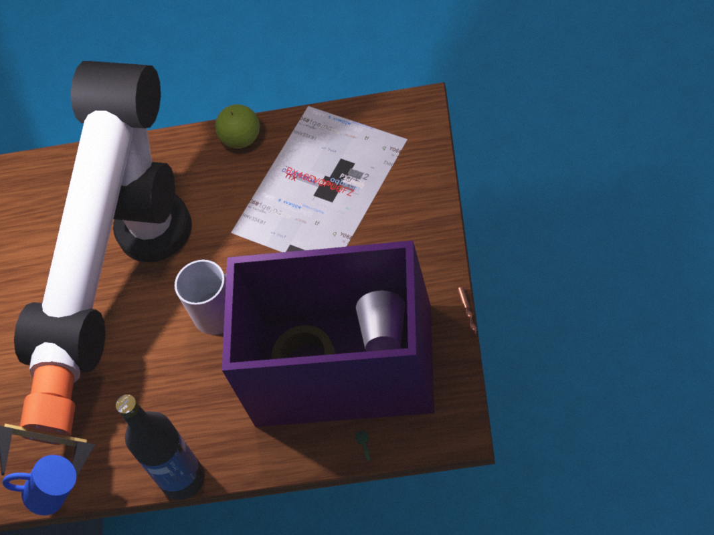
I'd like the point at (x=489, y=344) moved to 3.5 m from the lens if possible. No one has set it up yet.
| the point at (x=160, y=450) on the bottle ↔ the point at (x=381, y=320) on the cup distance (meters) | 0.4 |
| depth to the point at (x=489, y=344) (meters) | 3.2 |
